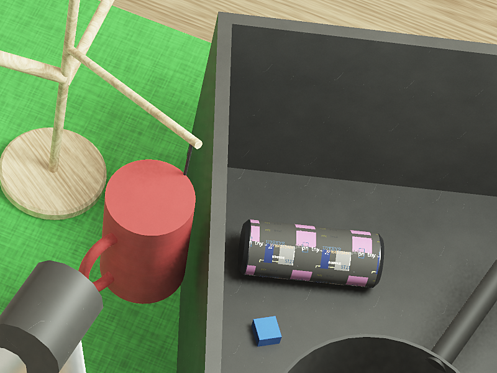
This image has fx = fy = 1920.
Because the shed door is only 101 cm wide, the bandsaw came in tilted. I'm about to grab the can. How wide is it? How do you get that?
Distance ≈ 182.9 cm
Opposite edges: (308, 281), (314, 226)
Apparent size = √((314 − 308)² + (281 − 226)²) = 55 px
Physical size = distance × apparent size ÷ focal length = 182.9 × 55 ÷ 1920 = 5.2 cm
